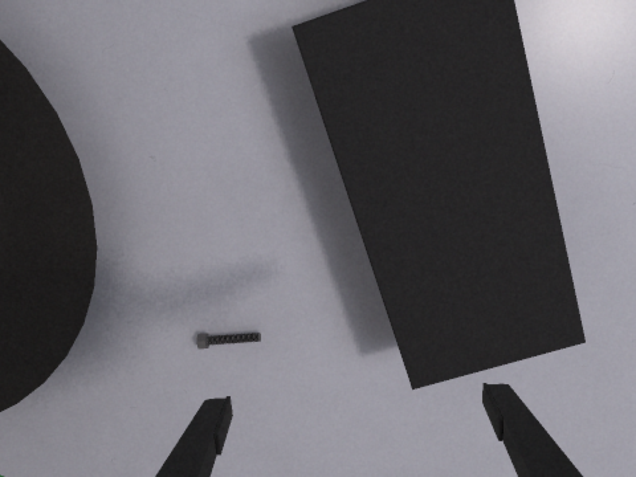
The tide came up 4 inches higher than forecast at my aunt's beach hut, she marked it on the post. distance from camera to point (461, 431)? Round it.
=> 12 inches
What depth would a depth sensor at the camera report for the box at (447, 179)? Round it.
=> 9 inches
